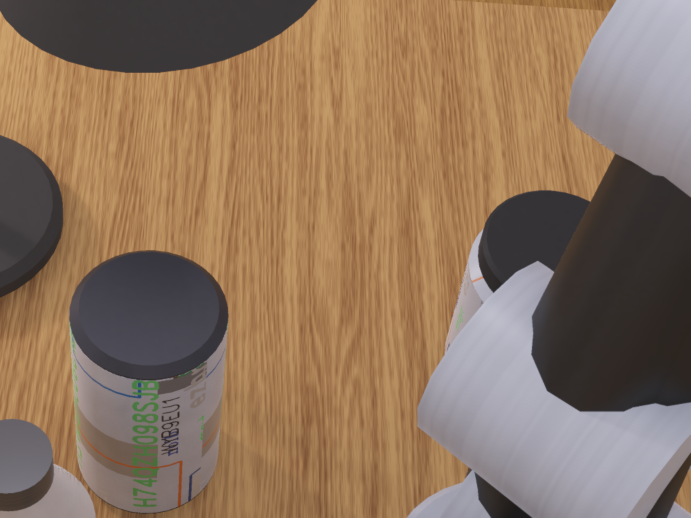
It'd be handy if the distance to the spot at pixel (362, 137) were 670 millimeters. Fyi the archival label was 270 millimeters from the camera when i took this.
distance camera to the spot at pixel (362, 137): 889 millimeters.
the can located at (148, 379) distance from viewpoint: 638 millimeters.
